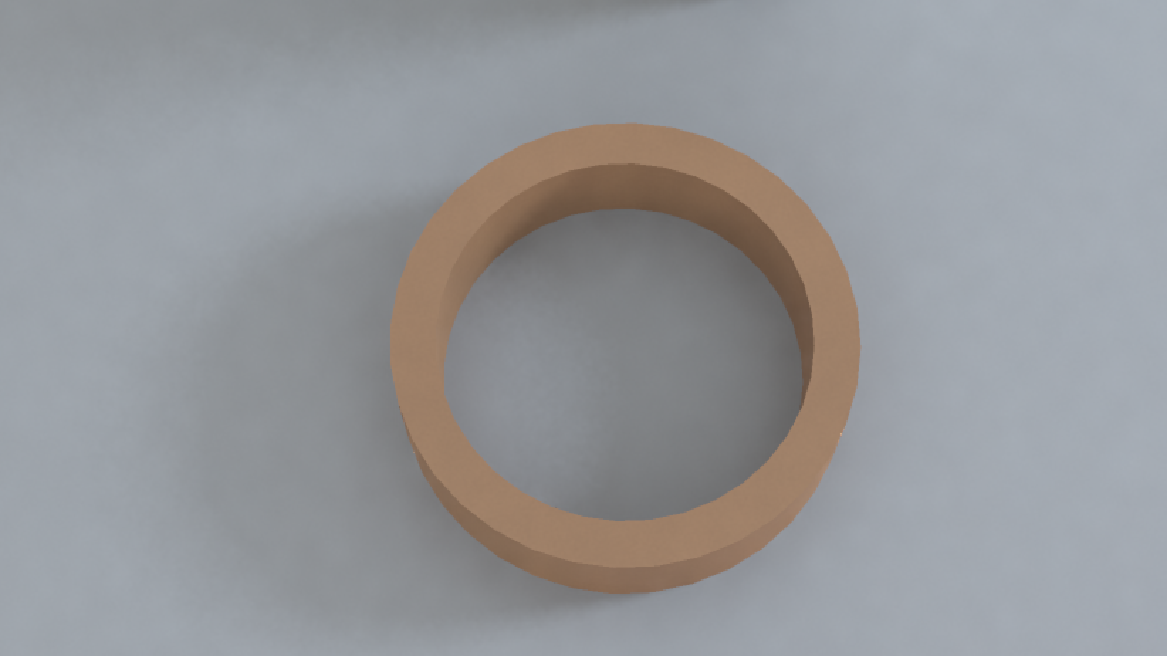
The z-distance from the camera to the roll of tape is 0.431 m.
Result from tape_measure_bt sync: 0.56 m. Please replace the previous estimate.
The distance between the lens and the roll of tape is 0.56 m.
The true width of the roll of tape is 0.122 m.
